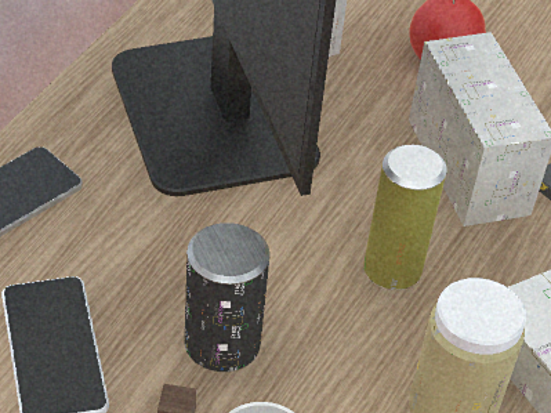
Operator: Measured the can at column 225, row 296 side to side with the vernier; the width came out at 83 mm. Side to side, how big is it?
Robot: 83 mm
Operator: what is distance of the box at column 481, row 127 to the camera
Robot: 1504 mm
